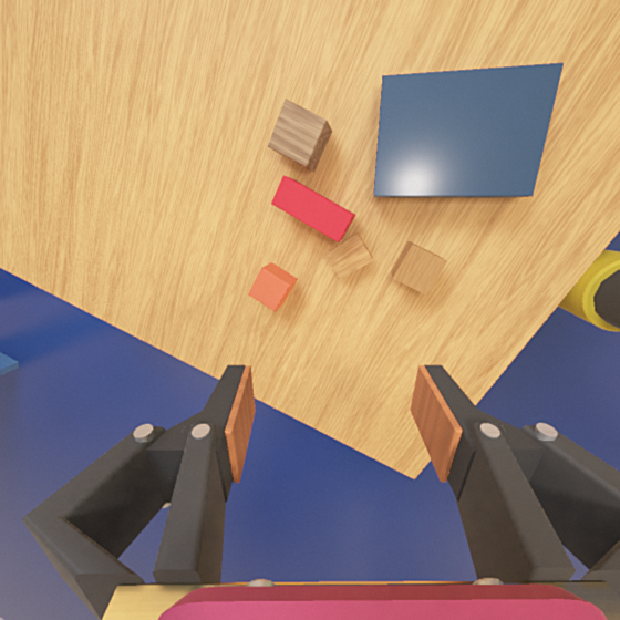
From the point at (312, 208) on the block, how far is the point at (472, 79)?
19.5cm
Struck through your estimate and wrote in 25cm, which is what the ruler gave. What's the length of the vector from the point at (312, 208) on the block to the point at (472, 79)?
25cm
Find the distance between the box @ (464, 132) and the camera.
38.4cm
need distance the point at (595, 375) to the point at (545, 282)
129.7cm
